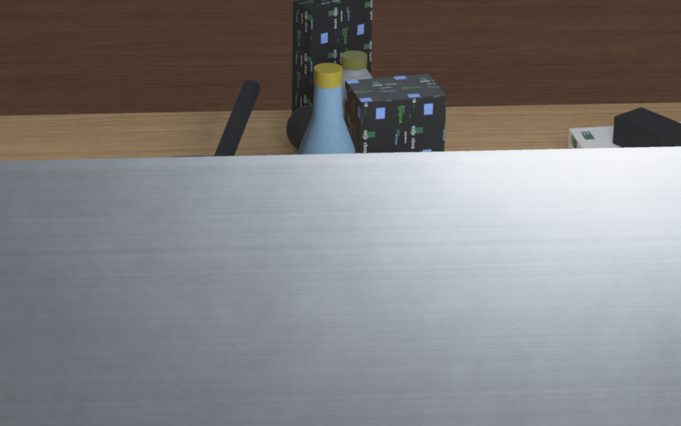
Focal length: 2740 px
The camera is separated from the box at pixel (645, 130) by 3.1 metres.
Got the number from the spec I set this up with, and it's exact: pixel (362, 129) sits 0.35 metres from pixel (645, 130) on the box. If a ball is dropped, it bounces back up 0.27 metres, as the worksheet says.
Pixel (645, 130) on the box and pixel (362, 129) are 0.35 metres apart.
